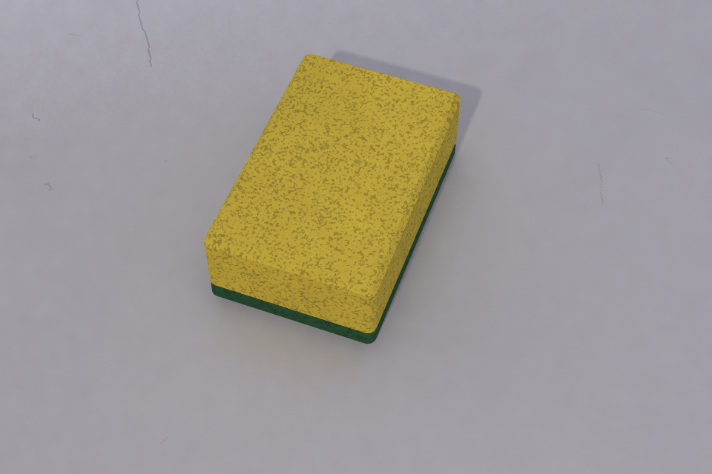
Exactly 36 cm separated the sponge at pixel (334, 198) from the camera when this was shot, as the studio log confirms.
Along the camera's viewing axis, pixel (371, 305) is 34.6 cm out.
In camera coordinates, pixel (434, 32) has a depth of 43.7 cm.
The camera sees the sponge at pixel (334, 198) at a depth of 36 cm.
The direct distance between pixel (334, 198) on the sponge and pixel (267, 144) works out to 2.8 cm.
